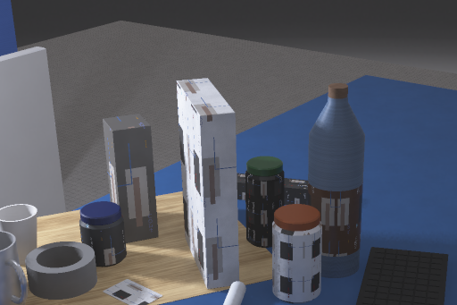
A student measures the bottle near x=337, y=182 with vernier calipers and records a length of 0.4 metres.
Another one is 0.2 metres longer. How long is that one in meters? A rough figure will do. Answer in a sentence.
Going by the figure you gave, it's 0.6 metres.
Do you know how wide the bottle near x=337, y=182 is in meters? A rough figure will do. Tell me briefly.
0.1 metres
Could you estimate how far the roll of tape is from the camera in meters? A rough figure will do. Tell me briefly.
Depth: 1.7 metres.
